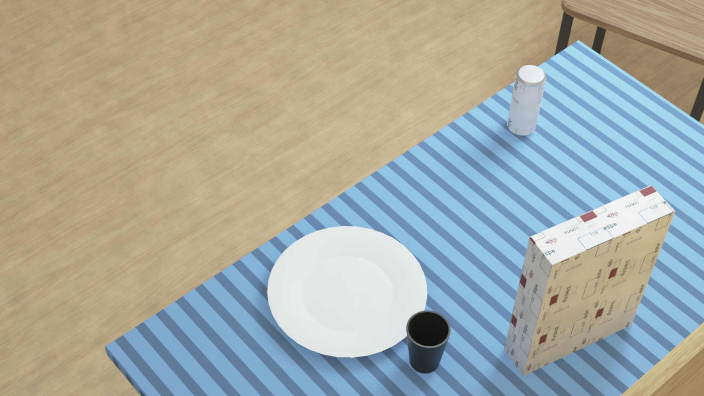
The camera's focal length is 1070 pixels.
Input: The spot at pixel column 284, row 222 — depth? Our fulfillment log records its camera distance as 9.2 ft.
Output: 9.2 ft
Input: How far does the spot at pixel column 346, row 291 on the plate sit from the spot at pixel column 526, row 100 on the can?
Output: approximately 1.6 ft
